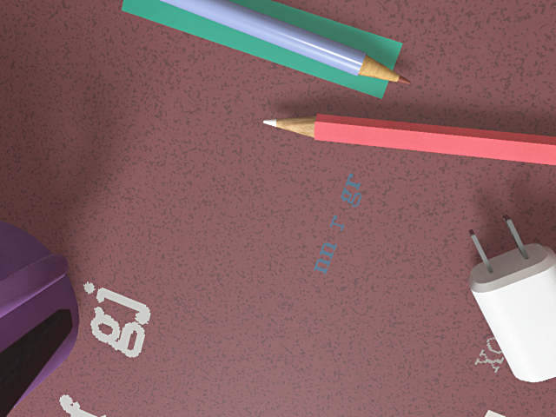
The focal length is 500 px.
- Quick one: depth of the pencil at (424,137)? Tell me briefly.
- Measured from the camera, the pencil at (424,137) is 17.8 centimetres away.
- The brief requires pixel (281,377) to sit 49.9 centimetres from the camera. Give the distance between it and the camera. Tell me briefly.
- Along the camera's viewing axis, pixel (281,377) is 22.7 centimetres out.
